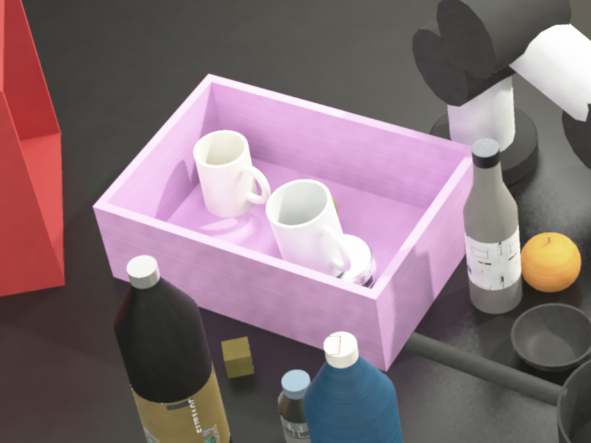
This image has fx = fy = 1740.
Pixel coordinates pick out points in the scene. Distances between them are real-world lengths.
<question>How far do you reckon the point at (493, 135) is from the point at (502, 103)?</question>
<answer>5 cm</answer>
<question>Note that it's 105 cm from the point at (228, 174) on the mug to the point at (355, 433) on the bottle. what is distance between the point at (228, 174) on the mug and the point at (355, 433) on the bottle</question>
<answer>105 cm</answer>
